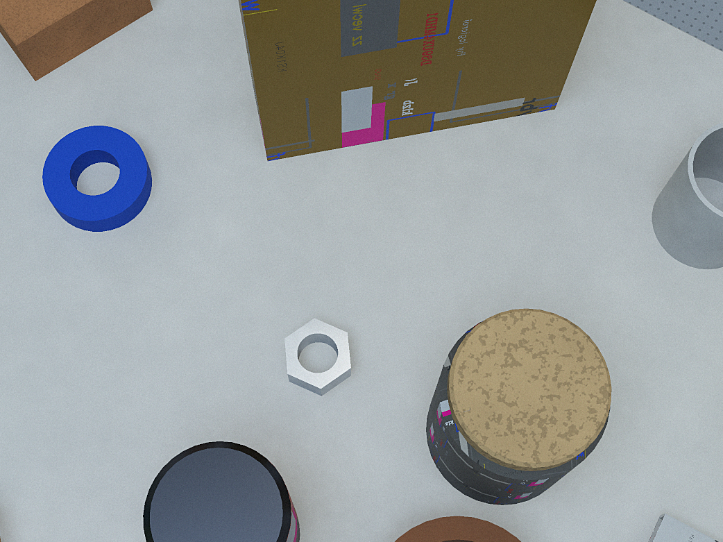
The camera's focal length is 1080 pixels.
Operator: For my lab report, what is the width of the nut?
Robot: 38 millimetres
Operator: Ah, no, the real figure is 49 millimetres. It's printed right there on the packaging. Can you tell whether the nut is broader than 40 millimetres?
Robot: yep
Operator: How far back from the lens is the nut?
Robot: 863 millimetres
